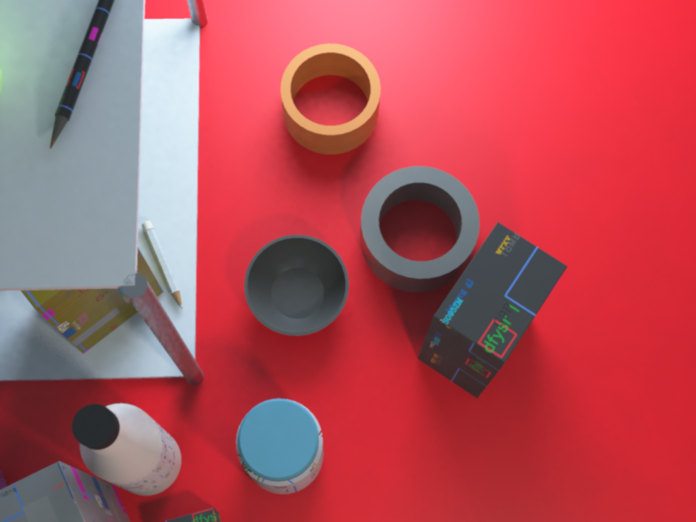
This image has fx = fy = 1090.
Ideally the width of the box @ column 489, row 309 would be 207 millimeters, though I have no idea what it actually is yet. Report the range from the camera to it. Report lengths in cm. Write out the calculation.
Actual size ≈ 6.4 cm
Opposite edges: (453, 286), (523, 333)
Size in the image = sqrt((523 - 453)^2 + (333 - 286)^2) = 84 px
Distance = focal length * actual size / size in the image = 1090 * 6.4 / 84 = 83.0 cm
